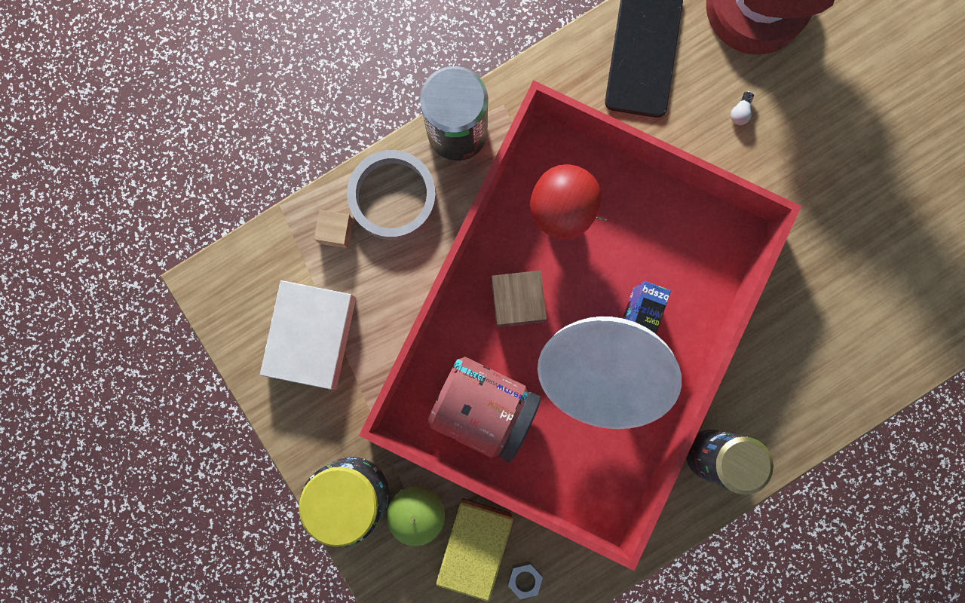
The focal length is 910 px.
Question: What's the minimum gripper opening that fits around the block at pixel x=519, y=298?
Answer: 5 centimeters.

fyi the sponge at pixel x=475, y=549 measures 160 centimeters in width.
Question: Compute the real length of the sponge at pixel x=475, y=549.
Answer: 9.2 centimeters.

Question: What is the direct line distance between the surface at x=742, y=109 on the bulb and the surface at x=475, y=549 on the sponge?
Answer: 54.5 centimeters.

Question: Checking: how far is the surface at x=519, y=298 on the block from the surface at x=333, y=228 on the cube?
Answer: 21 centimeters.

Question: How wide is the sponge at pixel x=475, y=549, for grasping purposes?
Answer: About 5.6 centimeters, going by the photo. Is 160 centimeters a typo?

